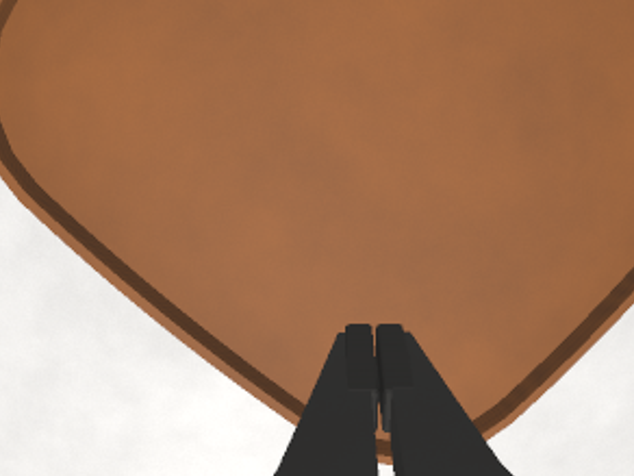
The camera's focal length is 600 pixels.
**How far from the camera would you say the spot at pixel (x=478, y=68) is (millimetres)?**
187

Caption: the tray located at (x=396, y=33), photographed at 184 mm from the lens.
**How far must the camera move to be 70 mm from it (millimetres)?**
114

